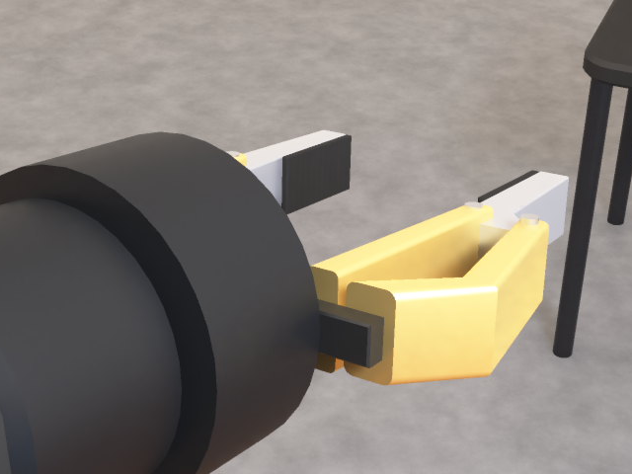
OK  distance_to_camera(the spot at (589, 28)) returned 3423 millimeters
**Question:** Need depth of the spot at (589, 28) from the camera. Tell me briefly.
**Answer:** You said it's 3423 millimeters.

